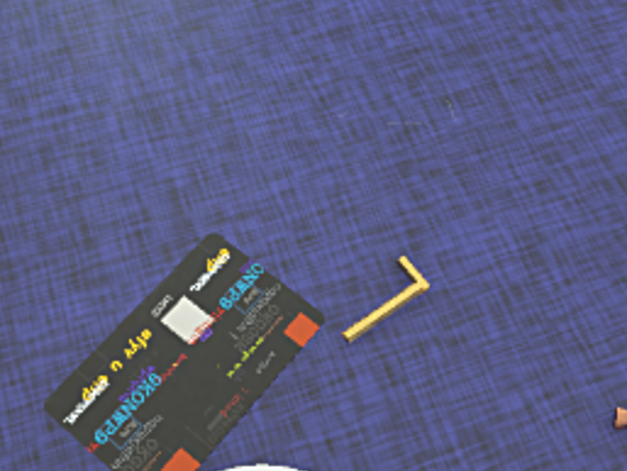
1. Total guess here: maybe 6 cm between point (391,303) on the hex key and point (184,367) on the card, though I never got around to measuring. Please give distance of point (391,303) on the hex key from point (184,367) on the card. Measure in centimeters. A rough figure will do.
7
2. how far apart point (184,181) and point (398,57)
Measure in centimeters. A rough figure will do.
10
